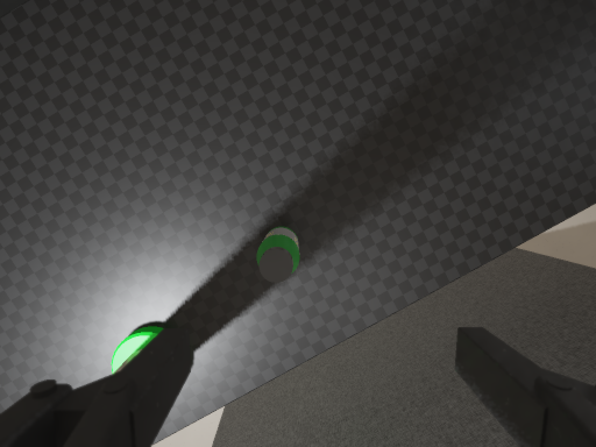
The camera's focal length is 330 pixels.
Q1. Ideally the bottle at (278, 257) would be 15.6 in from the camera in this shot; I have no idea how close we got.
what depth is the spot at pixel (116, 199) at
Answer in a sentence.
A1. Its depth is about 16.1 in.

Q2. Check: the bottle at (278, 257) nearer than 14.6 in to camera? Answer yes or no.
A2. yes

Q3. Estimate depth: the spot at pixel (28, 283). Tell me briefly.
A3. About 16.5 in from the camera.

